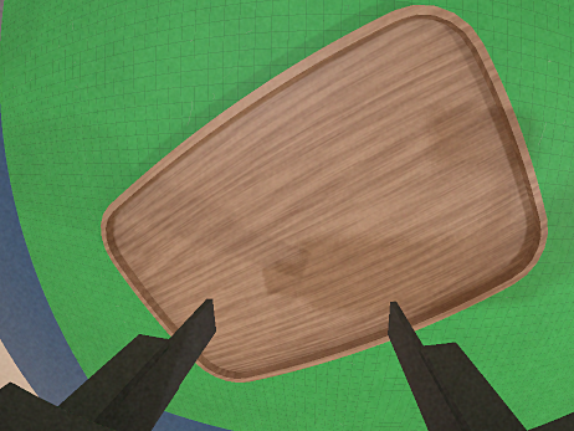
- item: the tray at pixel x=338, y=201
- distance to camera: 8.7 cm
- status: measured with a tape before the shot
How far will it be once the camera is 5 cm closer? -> That would be 3.7 cm.
